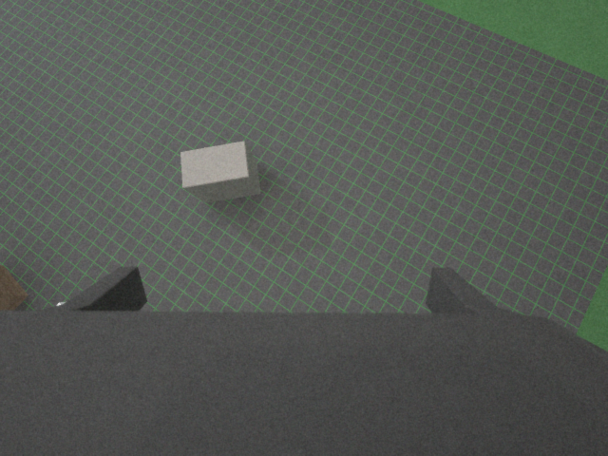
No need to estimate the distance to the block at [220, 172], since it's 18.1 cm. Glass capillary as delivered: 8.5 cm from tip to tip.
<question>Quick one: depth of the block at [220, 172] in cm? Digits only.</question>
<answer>18.1</answer>
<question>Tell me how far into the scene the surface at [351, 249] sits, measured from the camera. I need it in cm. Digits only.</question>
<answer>20.2</answer>
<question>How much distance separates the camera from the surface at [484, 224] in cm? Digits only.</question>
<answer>20</answer>
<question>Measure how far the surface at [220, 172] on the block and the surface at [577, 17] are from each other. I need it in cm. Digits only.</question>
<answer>191.7</answer>
